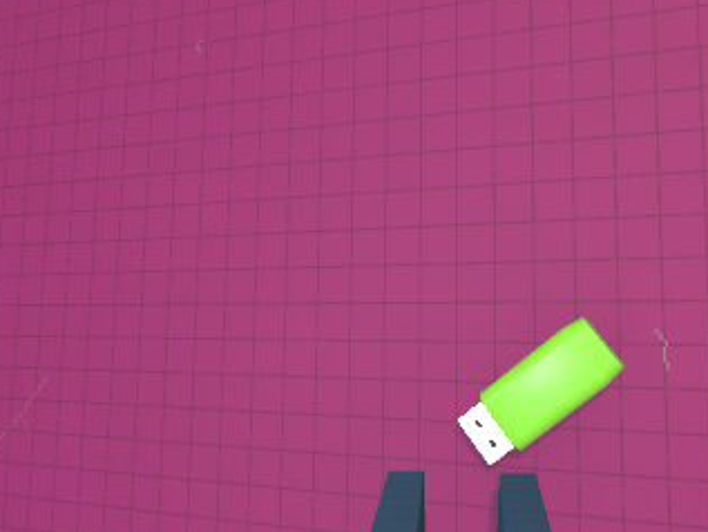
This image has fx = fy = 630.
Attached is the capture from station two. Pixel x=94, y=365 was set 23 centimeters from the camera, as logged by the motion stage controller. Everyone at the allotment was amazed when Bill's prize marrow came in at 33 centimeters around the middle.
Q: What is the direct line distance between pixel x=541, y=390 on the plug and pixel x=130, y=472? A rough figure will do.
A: About 14 centimeters.
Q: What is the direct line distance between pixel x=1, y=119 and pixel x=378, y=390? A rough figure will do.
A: About 18 centimeters.
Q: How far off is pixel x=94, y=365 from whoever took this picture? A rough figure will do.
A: 23 centimeters.
